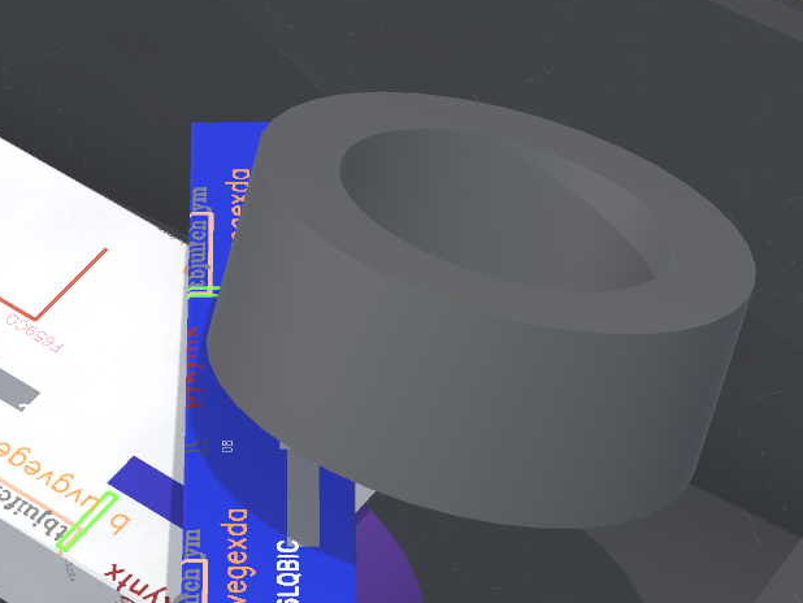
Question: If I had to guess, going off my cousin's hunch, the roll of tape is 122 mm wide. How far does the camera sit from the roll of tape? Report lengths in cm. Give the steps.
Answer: True span ≈ 11.1 cm
Edges: (232, 244), (724, 378)
Apparent span = √((724 - 232)² + (378 - 244)²) = 510 px
Focal length ≈ 4760 px
Distance from the camera = focal length · true span / apparent span = 4760 · 11.1 / 510 = 103.6 cm
